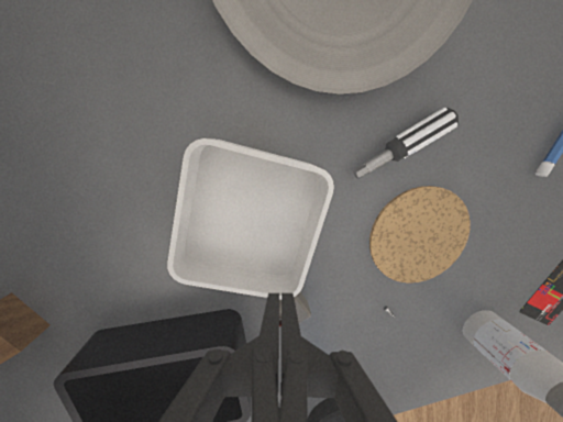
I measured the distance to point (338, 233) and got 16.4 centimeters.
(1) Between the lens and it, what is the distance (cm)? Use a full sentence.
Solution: Seen from the camera, point (338, 233) lies at a depth of 16.4 centimeters.
